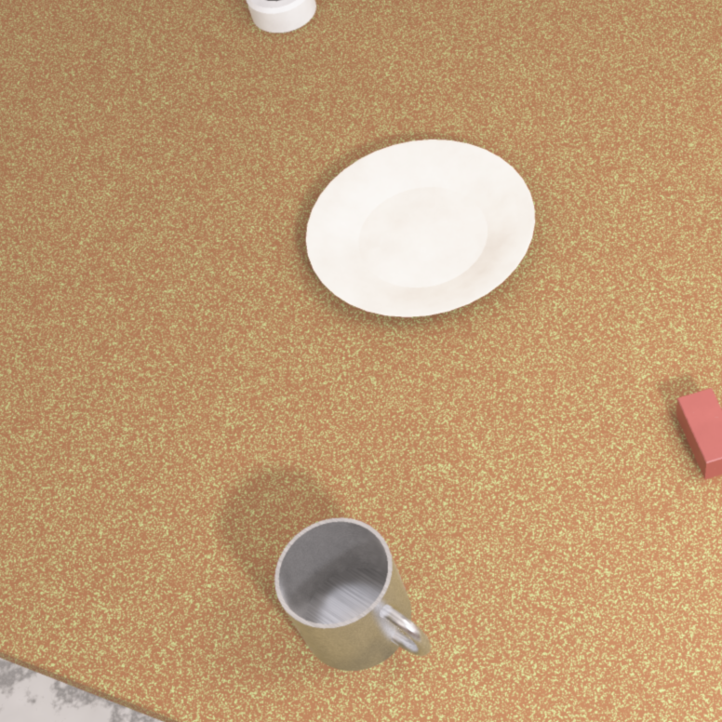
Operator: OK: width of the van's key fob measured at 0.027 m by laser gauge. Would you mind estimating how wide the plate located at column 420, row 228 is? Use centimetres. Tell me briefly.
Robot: I'd say 21.9 cm.
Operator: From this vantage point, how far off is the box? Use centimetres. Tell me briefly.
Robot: About 97.4 cm.
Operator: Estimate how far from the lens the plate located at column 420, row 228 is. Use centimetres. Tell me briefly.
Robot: The plate located at column 420, row 228 sits about 115.9 cm away.
